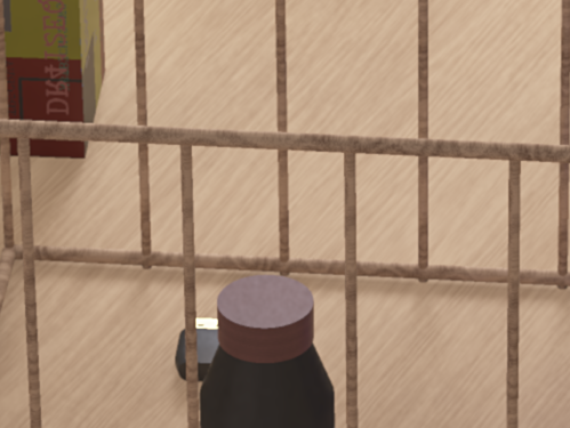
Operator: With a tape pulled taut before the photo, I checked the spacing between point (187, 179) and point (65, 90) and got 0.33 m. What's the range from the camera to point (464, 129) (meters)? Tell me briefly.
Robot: That's 1.89 m.
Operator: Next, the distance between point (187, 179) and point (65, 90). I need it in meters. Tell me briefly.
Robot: Straight line: 0.33 m.
